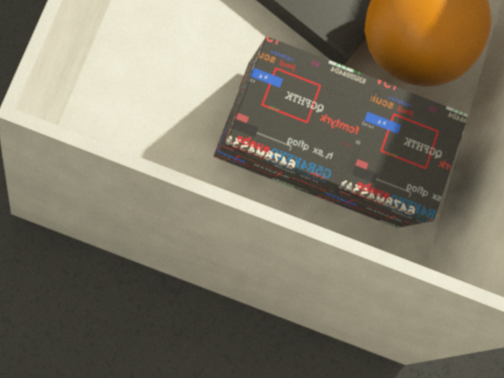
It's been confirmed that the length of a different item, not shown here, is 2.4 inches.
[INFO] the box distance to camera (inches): 24.6
